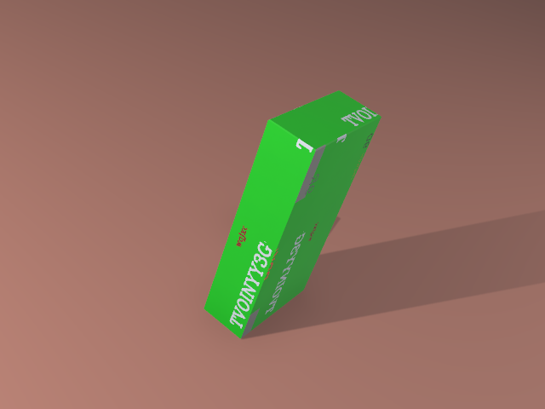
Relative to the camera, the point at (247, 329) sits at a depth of 54.5 cm.
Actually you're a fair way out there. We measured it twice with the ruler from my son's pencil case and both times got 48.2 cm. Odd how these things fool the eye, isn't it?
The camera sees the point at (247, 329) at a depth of 48.2 cm.
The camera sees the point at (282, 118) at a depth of 40.9 cm.
